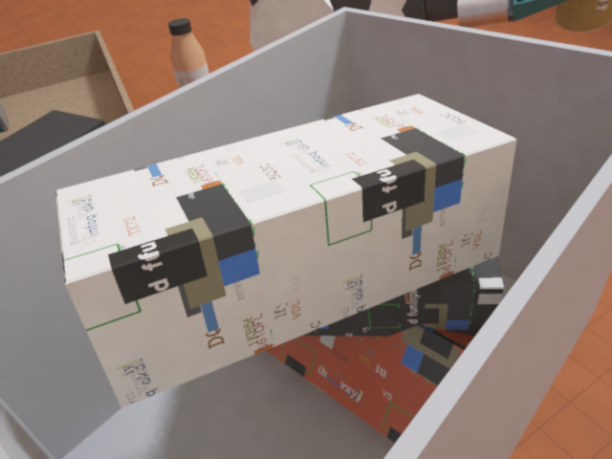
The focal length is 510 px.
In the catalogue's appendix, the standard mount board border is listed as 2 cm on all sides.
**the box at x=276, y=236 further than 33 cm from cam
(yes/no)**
no

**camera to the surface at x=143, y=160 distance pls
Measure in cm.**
34 cm

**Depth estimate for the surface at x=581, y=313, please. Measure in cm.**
36 cm

